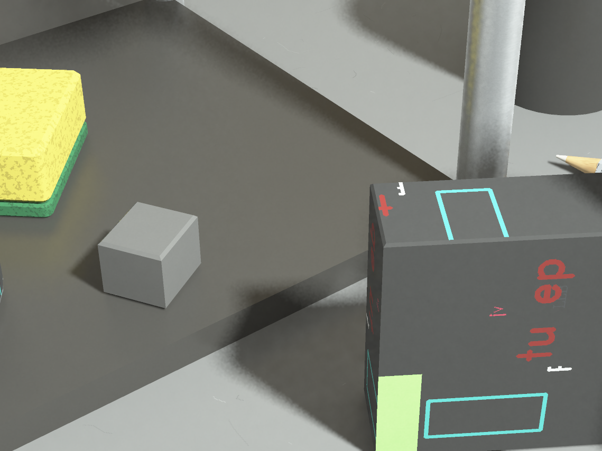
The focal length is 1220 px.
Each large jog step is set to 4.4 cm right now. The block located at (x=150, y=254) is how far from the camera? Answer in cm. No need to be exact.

Around 39 cm.

